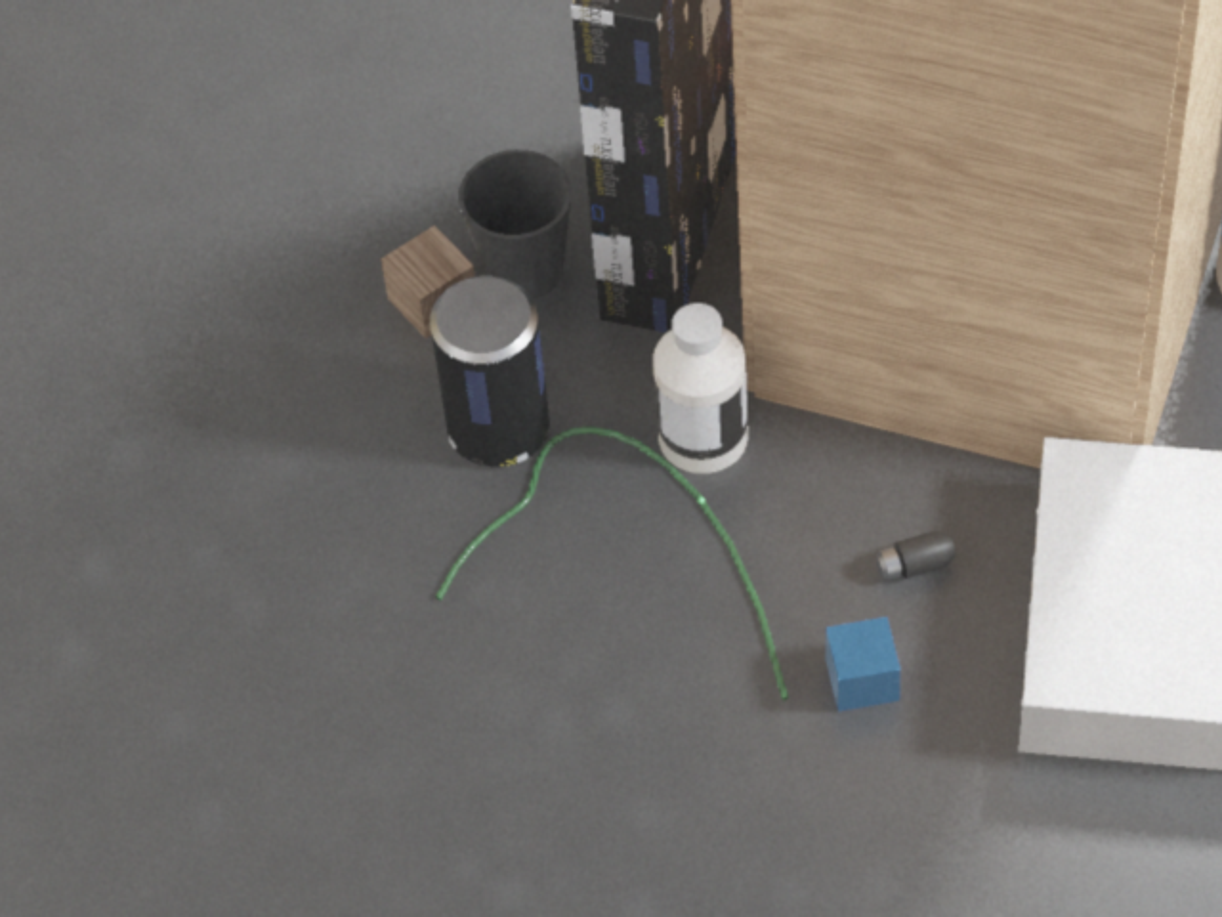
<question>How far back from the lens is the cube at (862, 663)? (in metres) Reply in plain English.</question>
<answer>I'd estimate 2.12 m.</answer>
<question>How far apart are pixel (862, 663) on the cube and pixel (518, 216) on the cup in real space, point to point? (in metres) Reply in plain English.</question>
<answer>Somewhere around 0.42 m.</answer>
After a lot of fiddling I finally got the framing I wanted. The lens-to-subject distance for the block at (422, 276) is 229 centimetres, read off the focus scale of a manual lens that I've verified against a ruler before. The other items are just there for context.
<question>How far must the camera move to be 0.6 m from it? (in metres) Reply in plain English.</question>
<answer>It works out to 1.69 m.</answer>
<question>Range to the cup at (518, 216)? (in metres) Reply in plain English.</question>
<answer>2.34 m from the camera.</answer>
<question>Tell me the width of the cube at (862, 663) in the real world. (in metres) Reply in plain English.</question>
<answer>0.04 m</answer>
